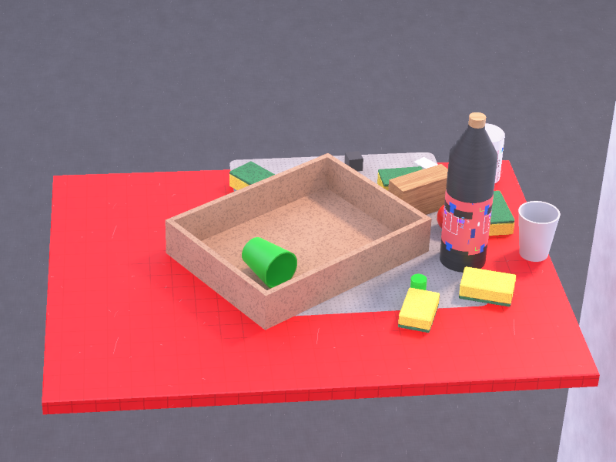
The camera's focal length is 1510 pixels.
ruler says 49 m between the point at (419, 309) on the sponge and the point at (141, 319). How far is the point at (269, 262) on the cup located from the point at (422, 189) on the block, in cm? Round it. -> 40 cm
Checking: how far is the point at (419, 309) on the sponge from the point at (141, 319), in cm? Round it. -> That 49 m doesn't fit this picture. I'd estimate 49 cm.
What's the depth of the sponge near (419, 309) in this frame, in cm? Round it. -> 269 cm
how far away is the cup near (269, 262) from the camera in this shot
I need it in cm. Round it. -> 273 cm
